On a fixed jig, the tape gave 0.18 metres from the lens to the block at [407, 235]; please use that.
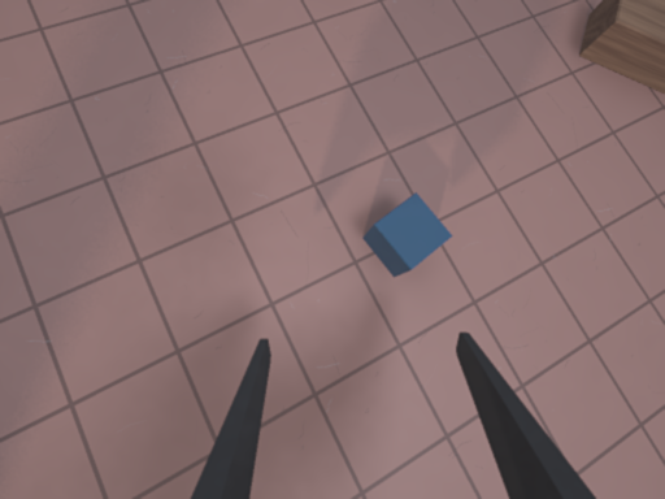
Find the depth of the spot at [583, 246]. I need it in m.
0.229 metres
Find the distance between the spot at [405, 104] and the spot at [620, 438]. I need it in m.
0.26 metres
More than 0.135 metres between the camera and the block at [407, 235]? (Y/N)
Y
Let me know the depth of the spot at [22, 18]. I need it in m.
0.215 metres
